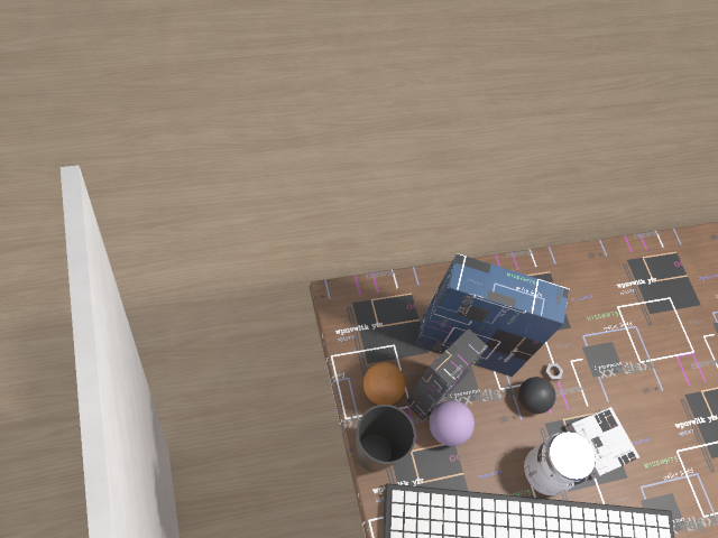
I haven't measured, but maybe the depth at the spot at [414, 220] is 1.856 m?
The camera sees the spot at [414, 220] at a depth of 2.441 m.
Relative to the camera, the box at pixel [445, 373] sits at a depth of 1.021 m.
